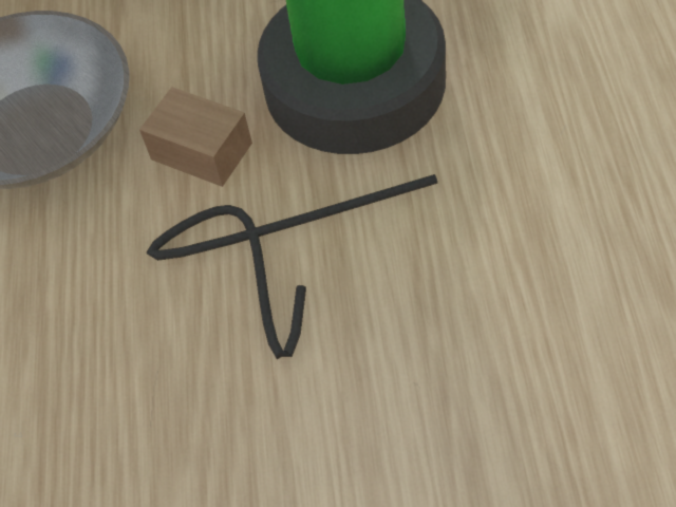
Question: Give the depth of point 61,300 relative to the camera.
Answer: 53 cm

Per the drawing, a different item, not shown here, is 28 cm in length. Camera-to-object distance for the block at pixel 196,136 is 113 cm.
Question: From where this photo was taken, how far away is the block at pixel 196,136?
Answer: 113 cm

